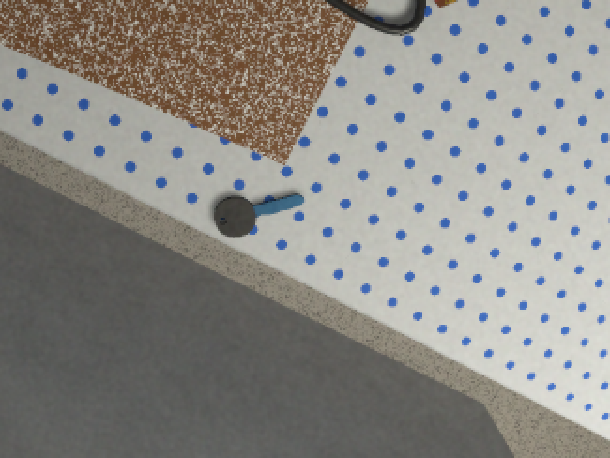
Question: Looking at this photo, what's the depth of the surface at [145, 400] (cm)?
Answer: 69 centimetres.

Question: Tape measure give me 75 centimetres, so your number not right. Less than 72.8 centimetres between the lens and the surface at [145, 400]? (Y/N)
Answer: N.

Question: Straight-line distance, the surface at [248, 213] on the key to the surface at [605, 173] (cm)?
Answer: 23.2 centimetres.

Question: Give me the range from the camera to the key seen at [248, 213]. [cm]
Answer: 43.8 centimetres.

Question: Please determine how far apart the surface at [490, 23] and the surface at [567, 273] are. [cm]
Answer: 17.6 centimetres.

